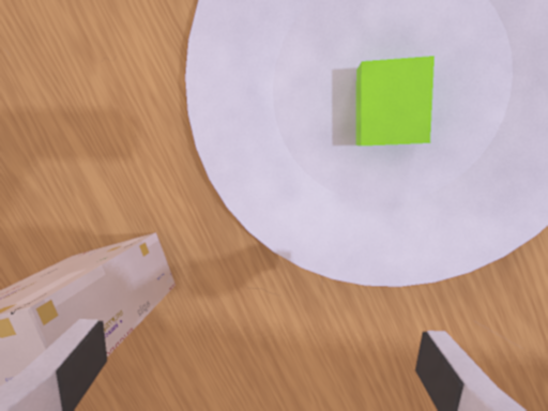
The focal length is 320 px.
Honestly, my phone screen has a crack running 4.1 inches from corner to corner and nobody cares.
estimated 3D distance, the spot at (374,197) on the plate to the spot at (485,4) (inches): 4.4
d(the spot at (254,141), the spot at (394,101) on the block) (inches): 3
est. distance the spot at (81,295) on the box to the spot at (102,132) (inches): 4.3
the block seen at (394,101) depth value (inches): 6.2
